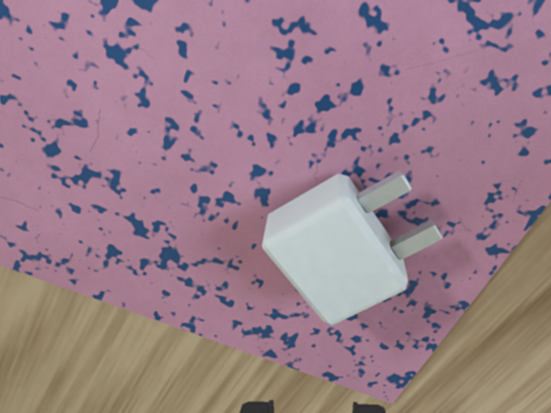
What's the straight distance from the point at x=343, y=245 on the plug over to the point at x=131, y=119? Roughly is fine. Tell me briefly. approx 8 cm
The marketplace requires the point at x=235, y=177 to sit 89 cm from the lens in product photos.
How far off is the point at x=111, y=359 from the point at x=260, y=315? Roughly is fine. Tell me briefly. Around 7 cm, point to point.
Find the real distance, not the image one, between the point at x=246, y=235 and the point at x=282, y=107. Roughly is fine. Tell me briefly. Somewhere around 5 cm.
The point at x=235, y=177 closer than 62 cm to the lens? yes
